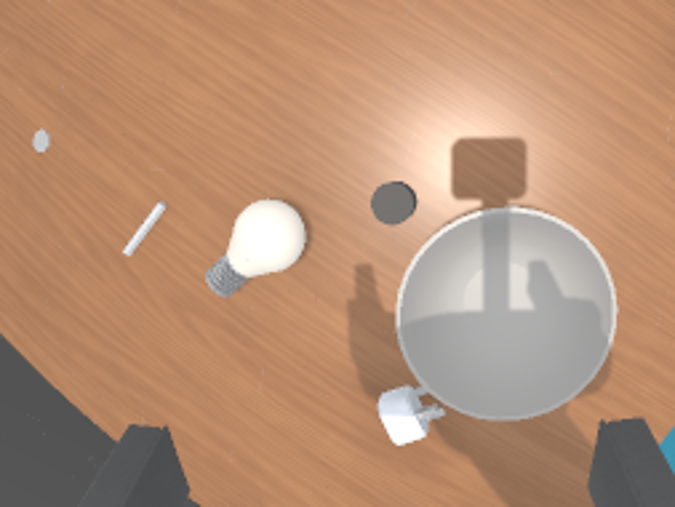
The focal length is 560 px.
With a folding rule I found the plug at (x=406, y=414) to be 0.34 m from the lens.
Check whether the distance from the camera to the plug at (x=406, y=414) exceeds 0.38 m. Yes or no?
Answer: no
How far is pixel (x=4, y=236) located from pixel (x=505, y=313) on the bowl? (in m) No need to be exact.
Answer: 0.42 m
